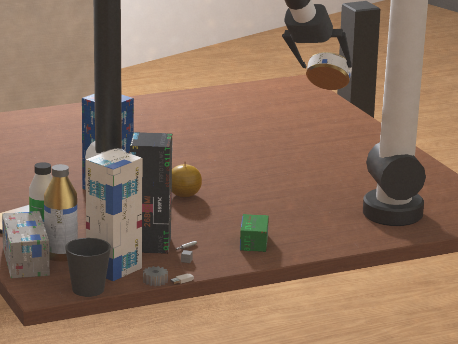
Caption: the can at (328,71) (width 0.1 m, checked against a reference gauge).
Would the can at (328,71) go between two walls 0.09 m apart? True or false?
false
